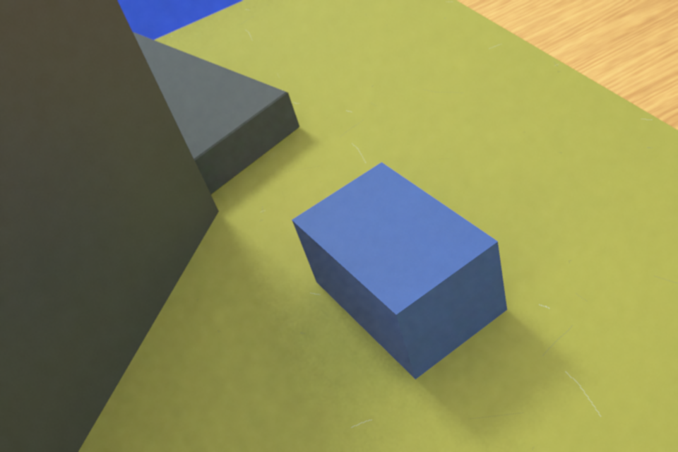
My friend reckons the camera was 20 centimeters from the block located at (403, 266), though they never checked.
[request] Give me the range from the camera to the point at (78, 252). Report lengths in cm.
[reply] 29.2 centimeters.
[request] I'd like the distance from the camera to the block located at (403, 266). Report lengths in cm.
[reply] 27.2 centimeters.
